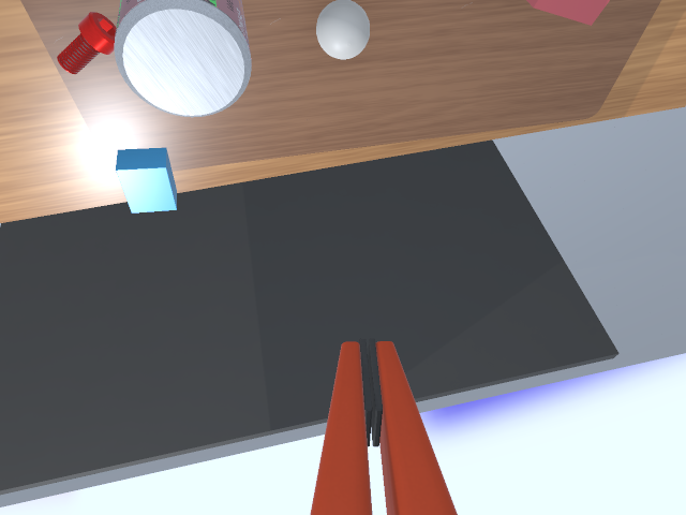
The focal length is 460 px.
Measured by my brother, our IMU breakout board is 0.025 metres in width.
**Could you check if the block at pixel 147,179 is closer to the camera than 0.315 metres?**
no

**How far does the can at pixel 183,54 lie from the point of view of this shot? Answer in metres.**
0.227 metres

